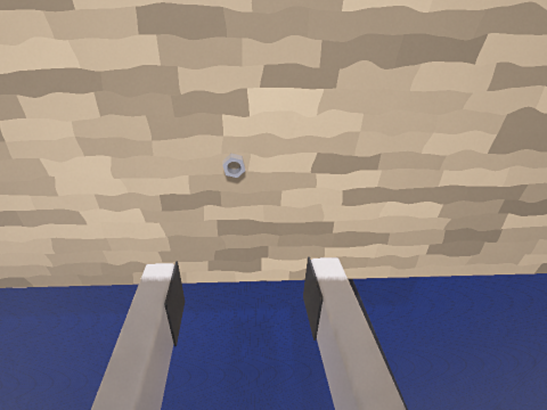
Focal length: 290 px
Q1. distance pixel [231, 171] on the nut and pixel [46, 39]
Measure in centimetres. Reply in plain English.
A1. Straight-line distance, pixel [231, 171] on the nut to pixel [46, 39]: 11.8 cm.

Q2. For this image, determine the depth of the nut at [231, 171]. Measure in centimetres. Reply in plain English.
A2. Relative to the camera, the nut at [231, 171] sits at a depth of 18.7 cm.

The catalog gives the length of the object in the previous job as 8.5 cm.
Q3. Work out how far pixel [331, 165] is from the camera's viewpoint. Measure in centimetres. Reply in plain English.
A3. The camera is separated from pixel [331, 165] by 19.6 cm.

